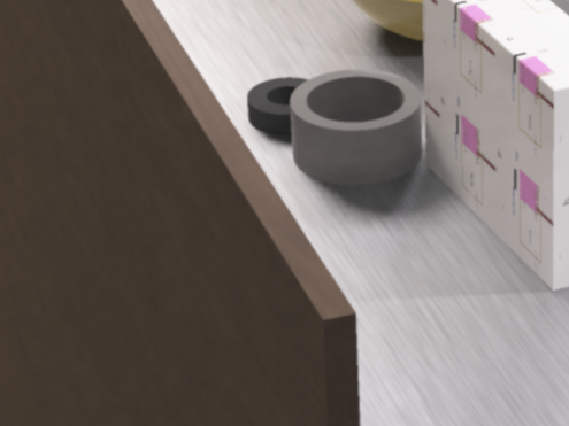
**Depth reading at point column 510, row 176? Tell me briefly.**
2.1 metres, roughly.

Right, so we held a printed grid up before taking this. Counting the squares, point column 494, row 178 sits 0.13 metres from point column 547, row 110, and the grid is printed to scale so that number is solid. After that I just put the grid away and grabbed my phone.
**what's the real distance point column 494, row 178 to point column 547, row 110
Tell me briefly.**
0.13 metres

